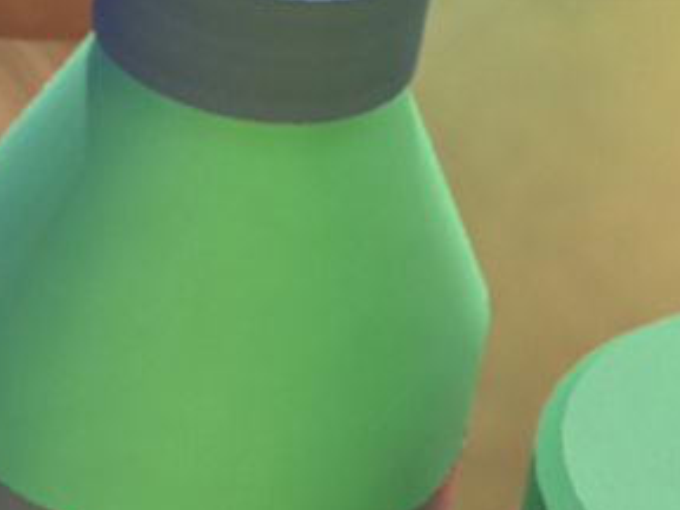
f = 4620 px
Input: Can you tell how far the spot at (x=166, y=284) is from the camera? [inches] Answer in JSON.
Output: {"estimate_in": 16.1}
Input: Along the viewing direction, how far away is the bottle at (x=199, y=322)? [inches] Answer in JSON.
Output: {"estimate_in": 16.1}
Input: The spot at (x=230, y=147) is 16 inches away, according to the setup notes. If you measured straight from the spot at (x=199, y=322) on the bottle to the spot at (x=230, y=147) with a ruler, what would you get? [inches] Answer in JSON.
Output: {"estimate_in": 0.6}
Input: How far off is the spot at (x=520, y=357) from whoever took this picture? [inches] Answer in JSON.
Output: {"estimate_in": 20.5}
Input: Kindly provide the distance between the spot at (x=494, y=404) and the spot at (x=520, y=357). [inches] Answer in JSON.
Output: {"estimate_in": 0.3}
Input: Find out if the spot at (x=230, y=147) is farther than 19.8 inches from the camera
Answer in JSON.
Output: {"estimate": false}
